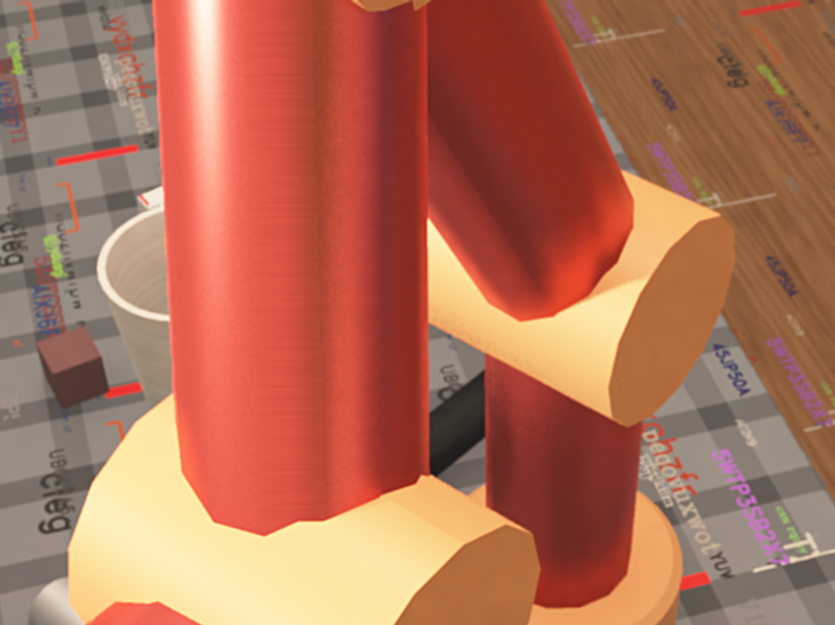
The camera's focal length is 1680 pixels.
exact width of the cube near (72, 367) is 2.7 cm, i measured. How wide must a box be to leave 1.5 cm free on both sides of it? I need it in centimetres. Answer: That comes to 5.7 cm.
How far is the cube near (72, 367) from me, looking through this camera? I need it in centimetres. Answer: The cube near (72, 367) sits 78.4 cm from the camera.
